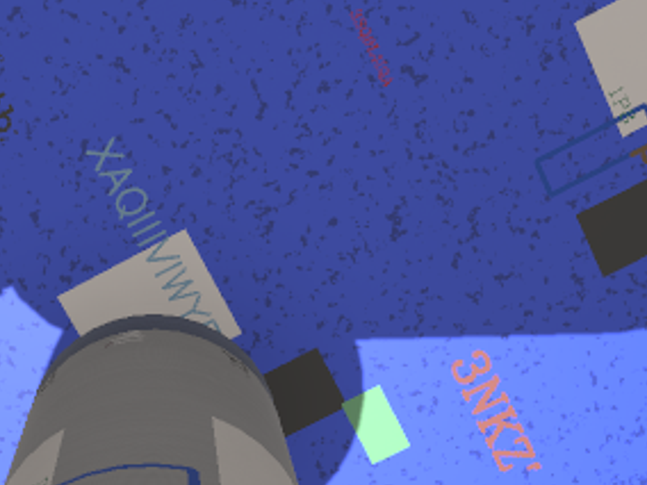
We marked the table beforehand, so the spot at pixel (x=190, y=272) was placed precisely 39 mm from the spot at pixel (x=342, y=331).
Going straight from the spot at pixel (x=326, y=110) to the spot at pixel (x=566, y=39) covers 55 mm.
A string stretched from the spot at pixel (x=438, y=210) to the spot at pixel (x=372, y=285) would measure 23 mm.
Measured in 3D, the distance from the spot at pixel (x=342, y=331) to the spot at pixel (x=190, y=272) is 39 mm.
